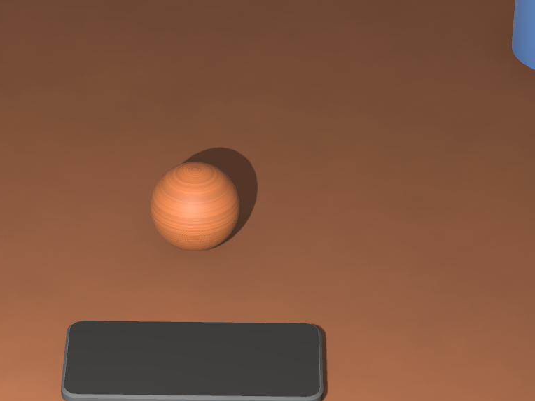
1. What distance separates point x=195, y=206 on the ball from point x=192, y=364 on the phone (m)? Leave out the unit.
0.12
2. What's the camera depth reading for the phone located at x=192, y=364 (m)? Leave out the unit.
1.51
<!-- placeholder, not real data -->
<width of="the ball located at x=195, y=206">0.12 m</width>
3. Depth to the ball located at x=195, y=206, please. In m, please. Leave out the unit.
1.58
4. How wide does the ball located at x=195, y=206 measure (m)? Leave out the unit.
0.06
